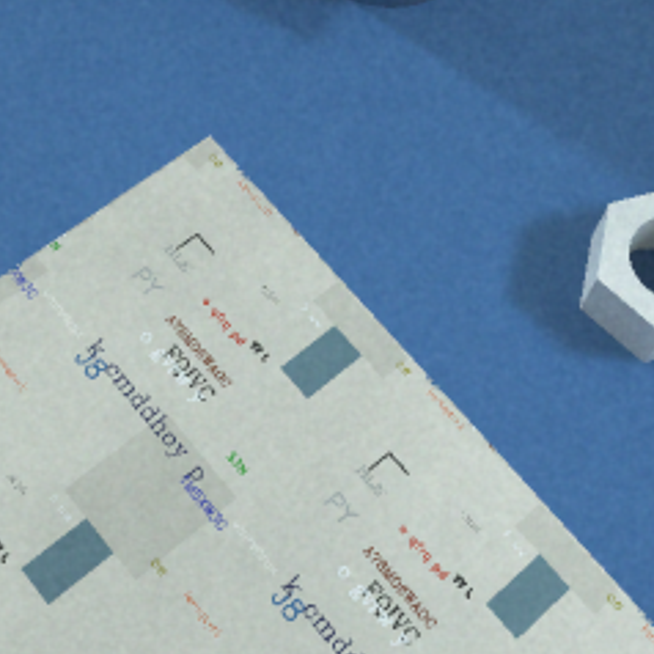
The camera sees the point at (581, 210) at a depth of 37.4 centimetres.
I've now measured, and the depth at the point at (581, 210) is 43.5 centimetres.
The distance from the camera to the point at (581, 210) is 43.5 centimetres.
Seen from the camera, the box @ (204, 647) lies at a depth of 26.8 centimetres.
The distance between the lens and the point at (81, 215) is 42.5 centimetres.
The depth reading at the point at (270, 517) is 27.7 centimetres.
